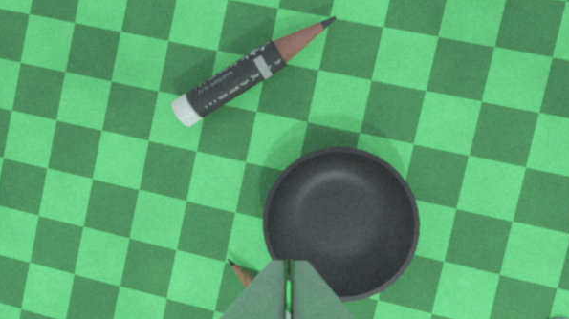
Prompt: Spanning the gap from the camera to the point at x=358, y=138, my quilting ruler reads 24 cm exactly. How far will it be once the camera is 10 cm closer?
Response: 14 cm.

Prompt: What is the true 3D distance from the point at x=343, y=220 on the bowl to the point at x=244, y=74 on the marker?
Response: 13.2 cm.

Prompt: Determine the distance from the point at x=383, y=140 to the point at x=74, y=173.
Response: 25.7 cm.

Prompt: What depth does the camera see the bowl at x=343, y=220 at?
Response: 23.8 cm.

